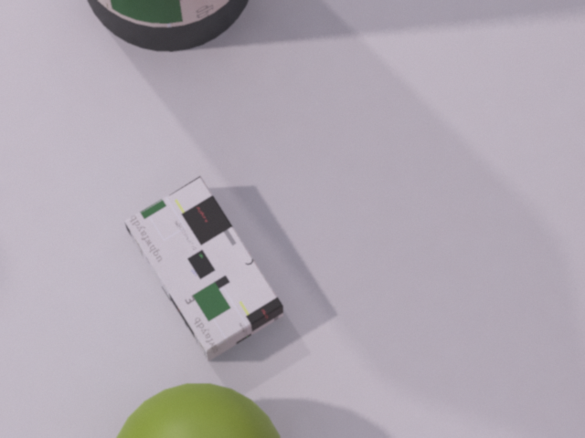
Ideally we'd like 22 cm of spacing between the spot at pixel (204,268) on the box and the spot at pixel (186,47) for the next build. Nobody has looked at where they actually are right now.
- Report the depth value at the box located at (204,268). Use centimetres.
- Close to 117.7 cm.
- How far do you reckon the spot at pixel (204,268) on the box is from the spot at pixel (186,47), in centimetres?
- They're about 12 cm apart.
